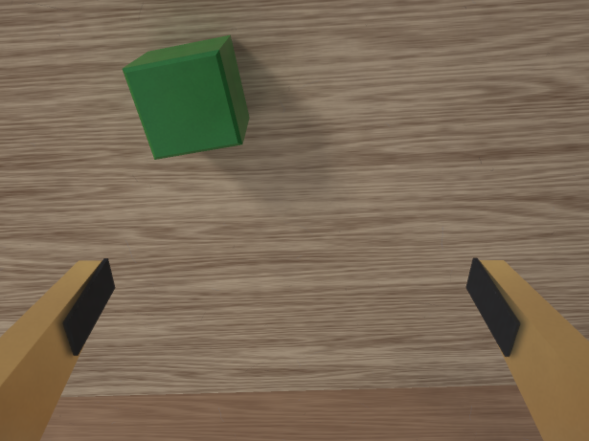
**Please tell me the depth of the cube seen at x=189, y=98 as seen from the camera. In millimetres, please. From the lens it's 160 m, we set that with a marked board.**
160 m can't be right. It looks like about 160mm.

